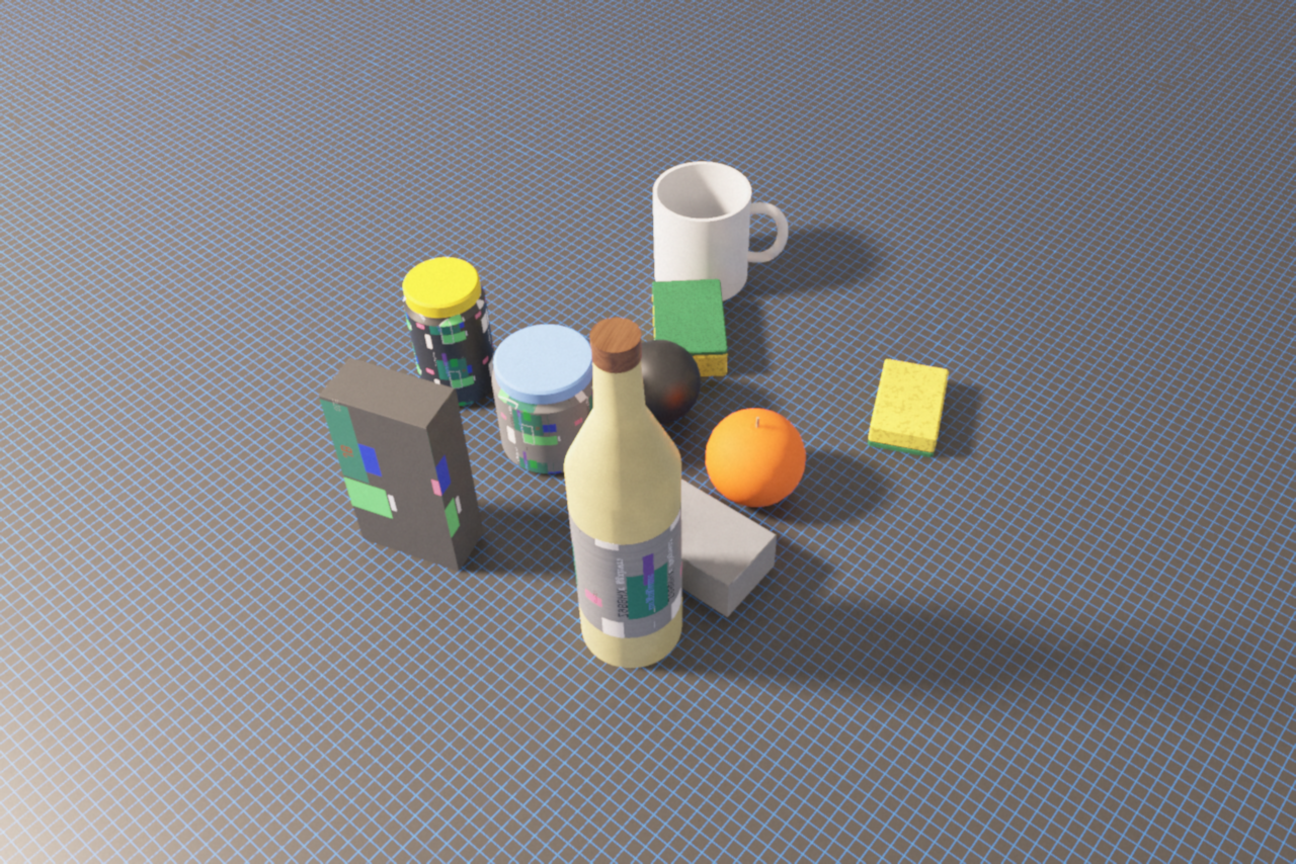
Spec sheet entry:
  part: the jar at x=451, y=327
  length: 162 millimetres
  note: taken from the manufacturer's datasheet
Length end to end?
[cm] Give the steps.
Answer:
Real size ≈ 16.2 cm (your figure)
So the length is 16.2 cm.
